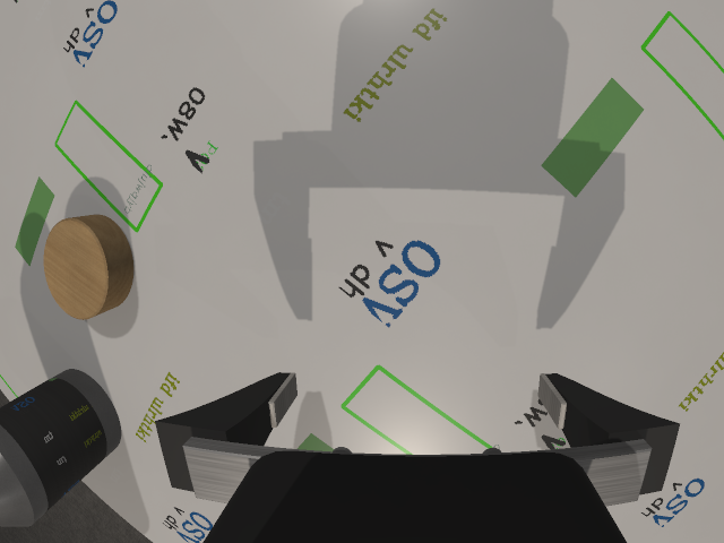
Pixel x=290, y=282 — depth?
180 mm from the camera.

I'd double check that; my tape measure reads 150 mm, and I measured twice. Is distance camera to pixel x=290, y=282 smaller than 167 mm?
Yes.

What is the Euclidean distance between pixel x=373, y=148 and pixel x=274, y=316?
69 mm

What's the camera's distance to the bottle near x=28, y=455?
The camera is 122 mm from the bottle near x=28, y=455.

